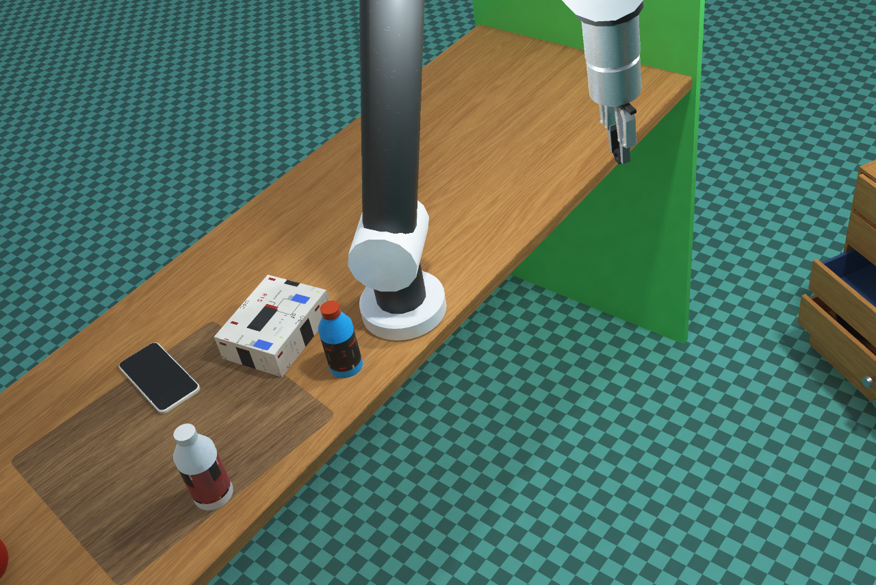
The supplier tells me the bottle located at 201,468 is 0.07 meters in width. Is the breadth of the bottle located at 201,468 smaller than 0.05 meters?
no

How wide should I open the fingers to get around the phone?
approx. 0.09 meters

